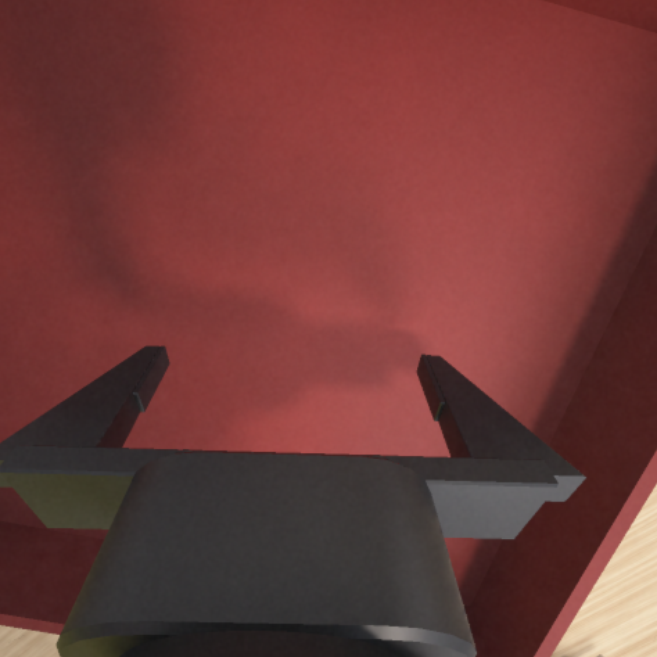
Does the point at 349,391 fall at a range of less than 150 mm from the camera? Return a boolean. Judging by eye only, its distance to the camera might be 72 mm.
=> true
